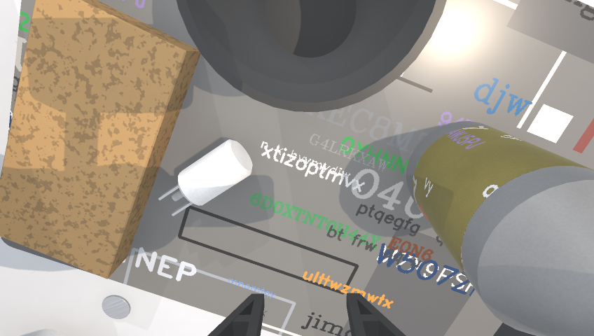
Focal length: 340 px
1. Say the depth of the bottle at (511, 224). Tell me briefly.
The bottle at (511, 224) sits about 11.8 cm away.
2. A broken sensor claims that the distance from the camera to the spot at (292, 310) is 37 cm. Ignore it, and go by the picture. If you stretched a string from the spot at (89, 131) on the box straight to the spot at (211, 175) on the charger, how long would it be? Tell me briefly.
My estimate is 7.2 cm.
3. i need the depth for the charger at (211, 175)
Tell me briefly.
Close to 19.7 cm.
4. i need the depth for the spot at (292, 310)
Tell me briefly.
The depth is 26 cm.
